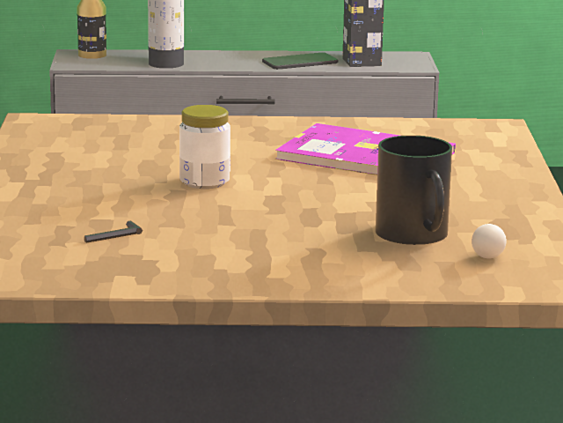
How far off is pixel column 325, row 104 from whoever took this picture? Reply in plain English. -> 12 ft or so.
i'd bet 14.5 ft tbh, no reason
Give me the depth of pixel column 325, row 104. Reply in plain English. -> About 12 ft from the camera.
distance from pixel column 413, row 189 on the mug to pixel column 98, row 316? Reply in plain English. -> I get 1.3 ft.
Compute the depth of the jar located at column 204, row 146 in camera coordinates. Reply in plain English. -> It's roughly 7.1 ft from the lens.
